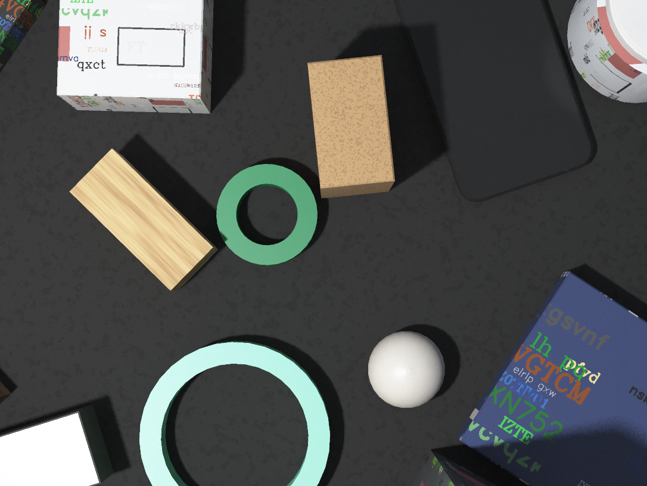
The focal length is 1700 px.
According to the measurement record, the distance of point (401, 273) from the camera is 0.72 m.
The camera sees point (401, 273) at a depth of 0.72 m.
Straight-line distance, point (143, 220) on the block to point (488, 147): 0.15 m.
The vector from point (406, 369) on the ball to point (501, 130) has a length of 0.11 m.
